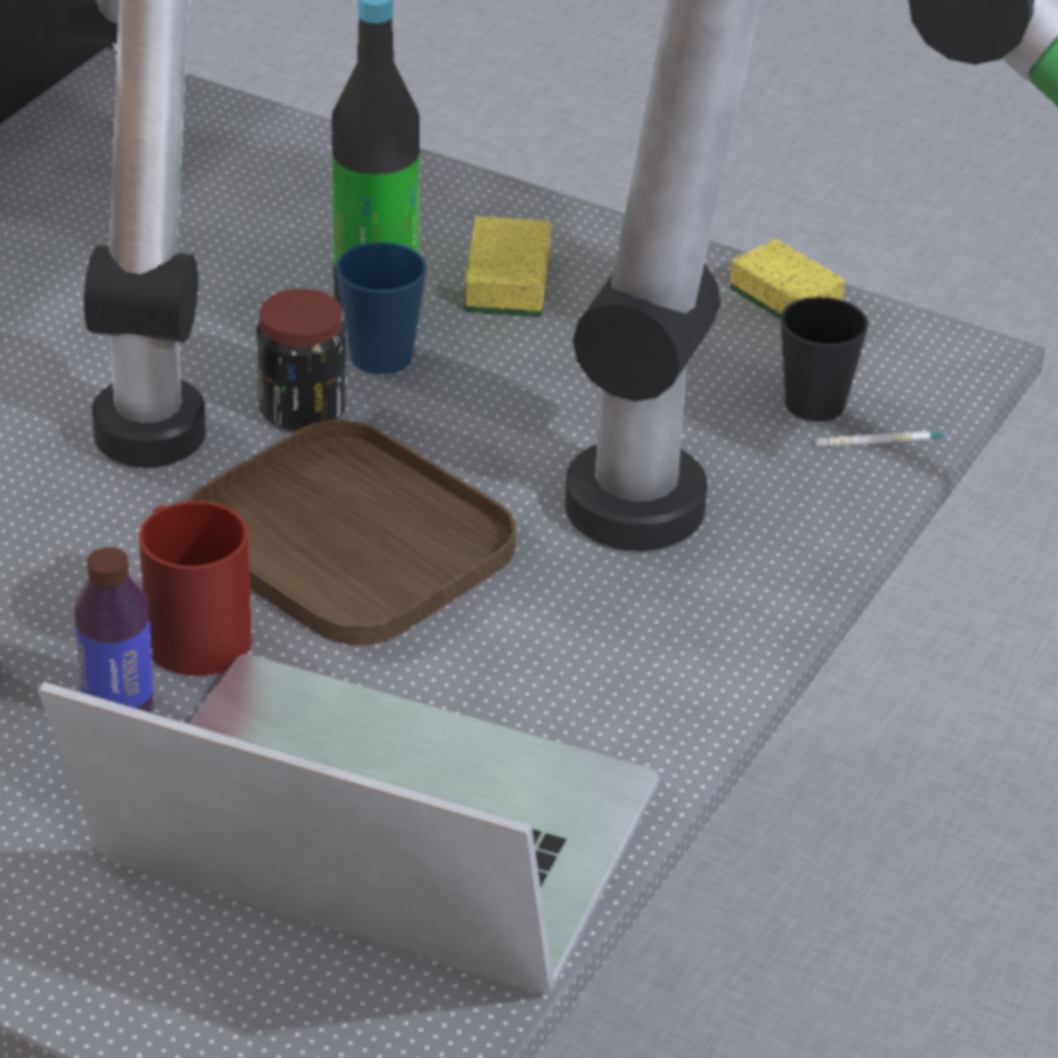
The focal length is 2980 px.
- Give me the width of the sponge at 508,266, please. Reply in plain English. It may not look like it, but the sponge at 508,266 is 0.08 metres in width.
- 0.08 metres
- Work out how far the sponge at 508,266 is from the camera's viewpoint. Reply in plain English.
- 3 metres from the camera.
